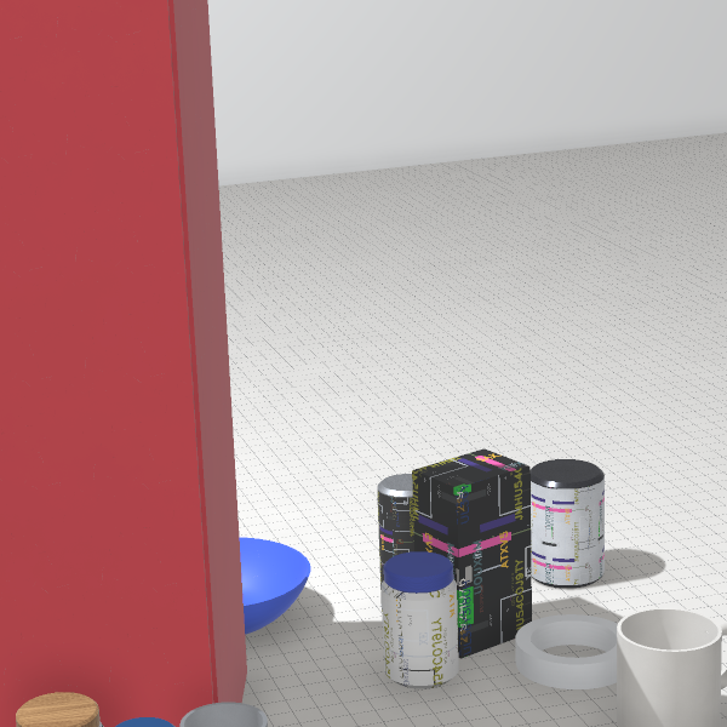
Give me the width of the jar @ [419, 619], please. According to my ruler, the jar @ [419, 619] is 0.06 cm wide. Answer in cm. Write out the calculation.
0.06 cm can't be right, so I'll go by the picture.
Distance from the camera ~ 167.8 cm
Edges: (383, 621), (457, 619)
Apparent size = sqrt((457 - 383)**2 + (621 - 619)**2) = 74 px
Focal length ~ 1930 px
Actual size = distance from the camera * apparent size / focal length = 167.8 * 74 / 1930 = 6.4 cm
